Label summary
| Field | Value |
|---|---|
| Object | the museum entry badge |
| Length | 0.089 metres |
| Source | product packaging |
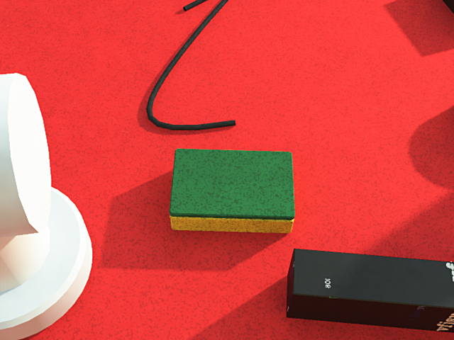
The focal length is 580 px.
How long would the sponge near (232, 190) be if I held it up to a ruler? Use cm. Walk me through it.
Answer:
Depth ≈ 49.7 cm
Edge pixels: (171, 189), (293, 192)
Apparent size = sqrt((293 - 171)^2 + (192 - 189)^2) = 122 px
Physical size = depth * apparent size / focal length = 49.7 * 122 / 580 = 10.5 cm
